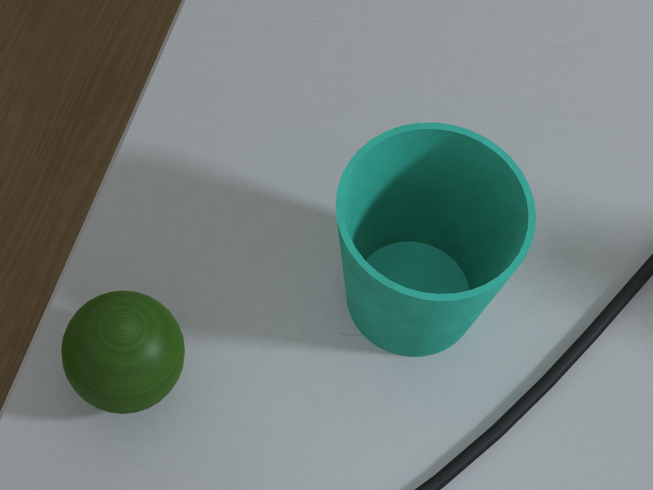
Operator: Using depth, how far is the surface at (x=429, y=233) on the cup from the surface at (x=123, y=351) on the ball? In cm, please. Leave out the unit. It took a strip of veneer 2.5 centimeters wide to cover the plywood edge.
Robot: 15.2
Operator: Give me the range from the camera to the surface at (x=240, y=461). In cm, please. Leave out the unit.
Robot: 84.6
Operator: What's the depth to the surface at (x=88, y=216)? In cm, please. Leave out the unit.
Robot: 89.1
